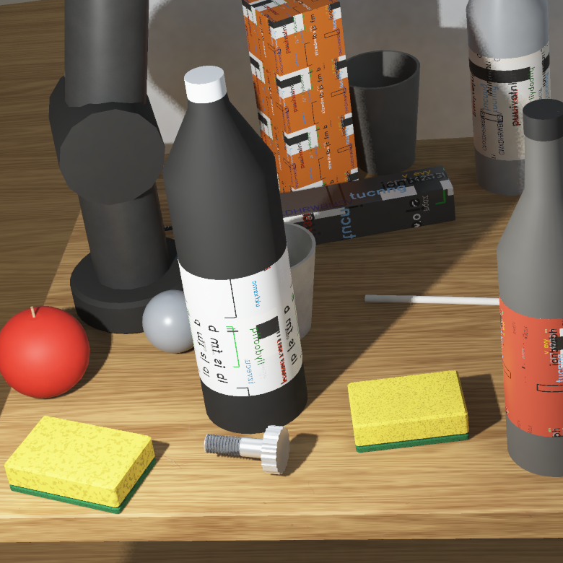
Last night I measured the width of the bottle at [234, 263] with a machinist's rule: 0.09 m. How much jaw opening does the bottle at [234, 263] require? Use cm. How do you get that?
Actual size ~ 9.0 cm (as stated)
So the width is 9.0 cm.
